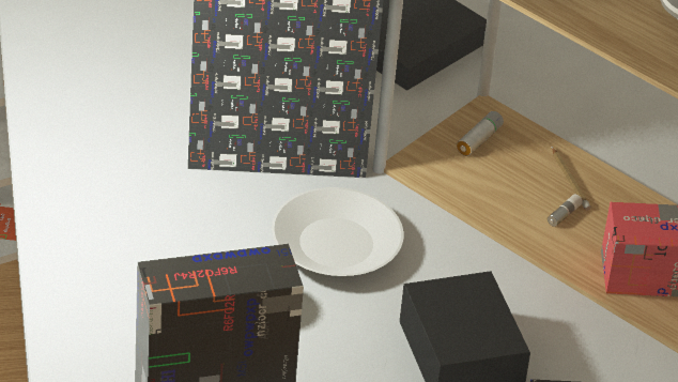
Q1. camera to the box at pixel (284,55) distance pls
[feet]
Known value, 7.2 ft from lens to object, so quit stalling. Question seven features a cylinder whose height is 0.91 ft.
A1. 7.2 ft

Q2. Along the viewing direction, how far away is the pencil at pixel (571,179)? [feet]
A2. 7.5 ft

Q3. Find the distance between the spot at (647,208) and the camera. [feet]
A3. 7.2 ft

